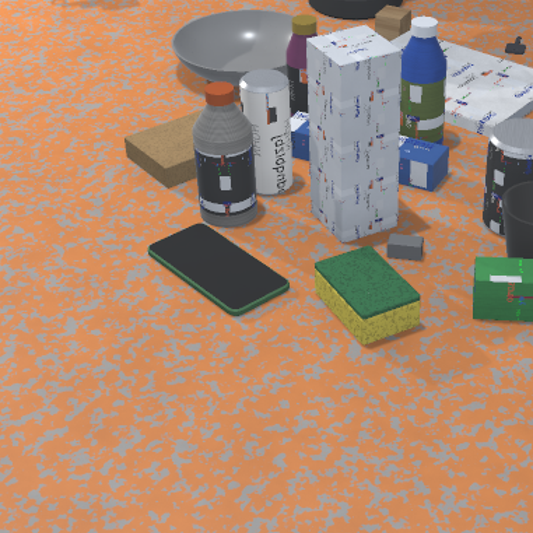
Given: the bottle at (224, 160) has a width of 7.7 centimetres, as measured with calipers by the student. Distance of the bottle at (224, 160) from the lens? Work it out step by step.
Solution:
Physical size ≈ 7.7 cm (given)
Edge pixels: (194, 157), (253, 152)
Size in the image = √((253 − 194)² + (157 − 152)²) = 59 px
Focal length ≈ 1160 px
Depth = focal length × physical size / size in the image = 1160 × 7.7 / 59 = 151.4 cm
